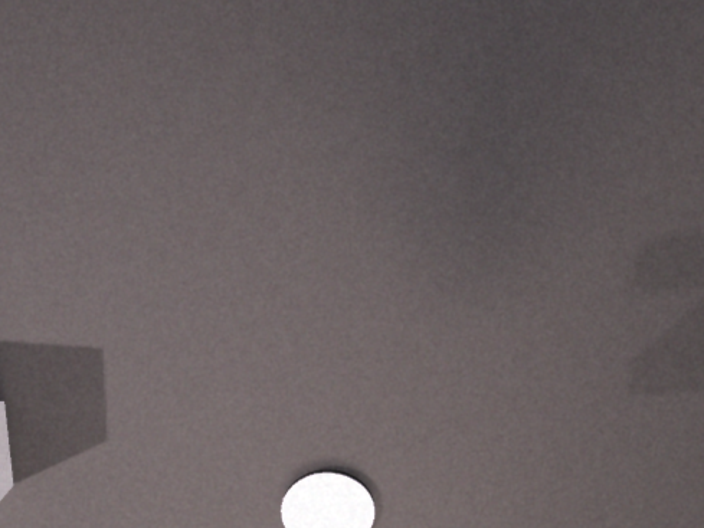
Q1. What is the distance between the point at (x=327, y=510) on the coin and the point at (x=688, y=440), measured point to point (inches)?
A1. Close to 3.9 inches.

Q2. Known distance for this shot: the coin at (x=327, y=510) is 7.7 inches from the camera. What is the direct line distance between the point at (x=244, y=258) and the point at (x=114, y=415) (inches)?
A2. Straight line: 2.3 inches.

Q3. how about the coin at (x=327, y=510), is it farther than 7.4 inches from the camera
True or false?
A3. true

